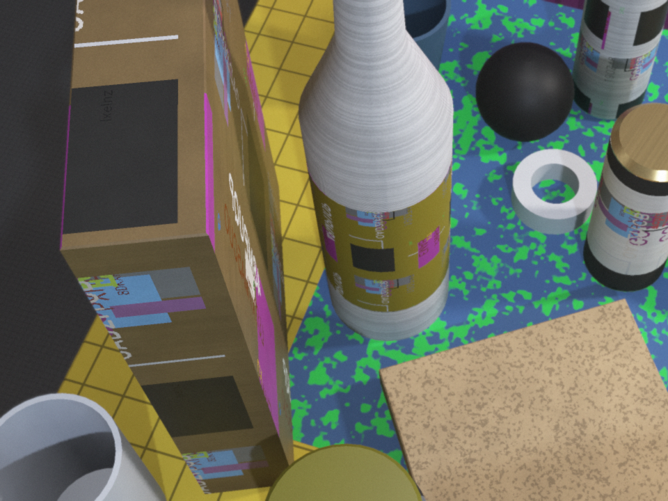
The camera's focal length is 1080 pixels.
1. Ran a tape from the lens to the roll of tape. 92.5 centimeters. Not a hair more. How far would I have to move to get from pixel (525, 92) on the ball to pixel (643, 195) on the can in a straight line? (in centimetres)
17.8 centimeters
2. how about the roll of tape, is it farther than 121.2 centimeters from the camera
no
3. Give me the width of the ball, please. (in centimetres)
8.3 centimeters
